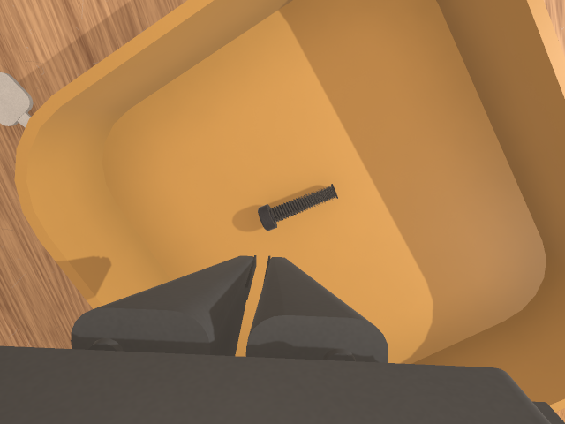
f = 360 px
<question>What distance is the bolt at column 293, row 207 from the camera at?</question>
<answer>approx. 0.214 metres</answer>
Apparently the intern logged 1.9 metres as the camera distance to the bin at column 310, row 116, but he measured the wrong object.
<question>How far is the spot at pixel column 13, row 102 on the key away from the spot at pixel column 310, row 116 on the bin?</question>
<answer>approx. 0.176 metres</answer>
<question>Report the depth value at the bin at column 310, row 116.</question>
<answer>approx. 0.212 metres</answer>
